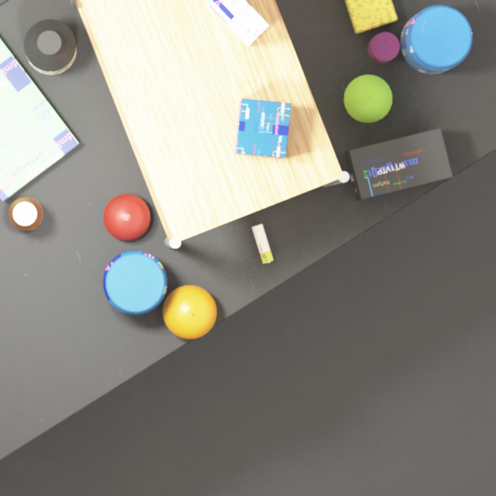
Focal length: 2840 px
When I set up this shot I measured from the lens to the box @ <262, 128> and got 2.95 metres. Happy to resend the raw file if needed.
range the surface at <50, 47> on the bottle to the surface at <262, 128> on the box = 0.29 metres
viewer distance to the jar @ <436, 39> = 3.15 metres
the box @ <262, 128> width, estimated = 0.05 metres
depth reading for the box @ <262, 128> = 2.95 metres
